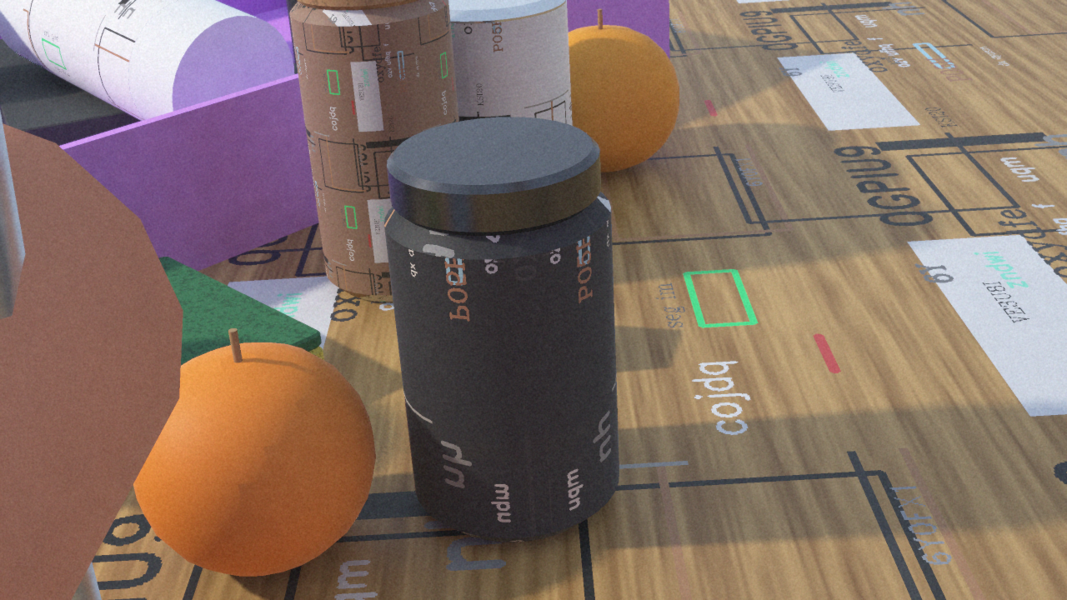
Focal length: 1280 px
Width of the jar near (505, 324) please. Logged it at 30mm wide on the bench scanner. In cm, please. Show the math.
Real size = 3.0 cm (your figure)
Answer: 3.0 cm
